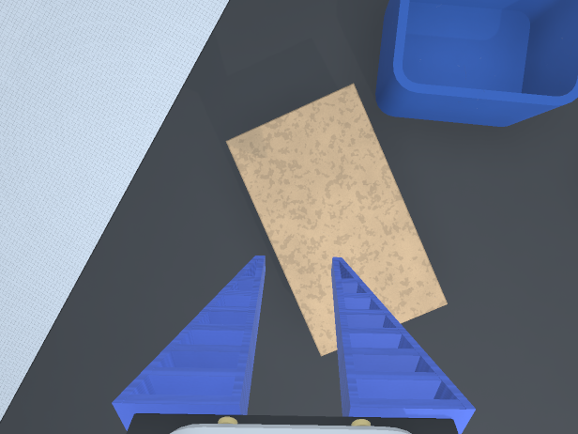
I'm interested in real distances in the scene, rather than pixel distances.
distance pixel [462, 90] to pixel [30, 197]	1456 mm
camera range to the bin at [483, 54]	247 mm
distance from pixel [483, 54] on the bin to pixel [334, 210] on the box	168 mm
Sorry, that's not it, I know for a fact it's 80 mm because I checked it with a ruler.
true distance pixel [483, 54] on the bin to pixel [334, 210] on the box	80 mm
